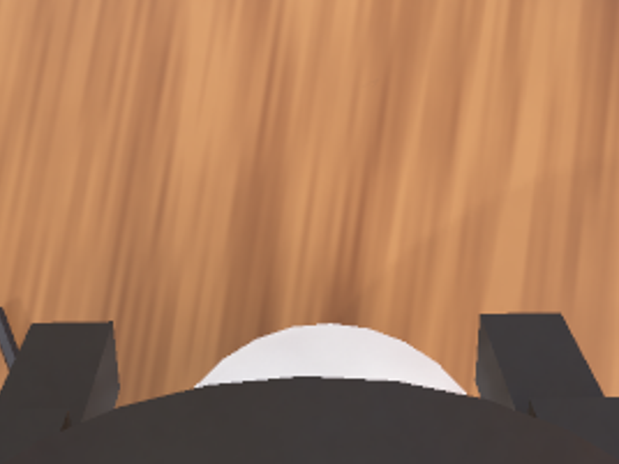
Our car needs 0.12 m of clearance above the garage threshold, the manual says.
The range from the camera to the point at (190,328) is 0.221 m.
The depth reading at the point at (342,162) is 0.225 m.
